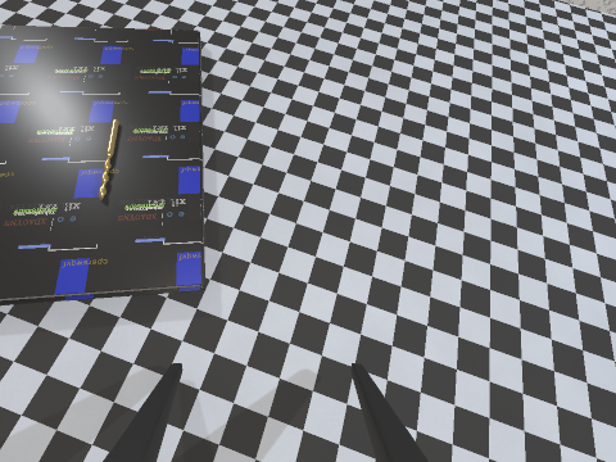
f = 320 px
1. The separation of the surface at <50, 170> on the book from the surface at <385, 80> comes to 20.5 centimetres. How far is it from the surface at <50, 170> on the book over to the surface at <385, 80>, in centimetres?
20.5 centimetres
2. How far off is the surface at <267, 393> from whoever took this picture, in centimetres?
12.2 centimetres
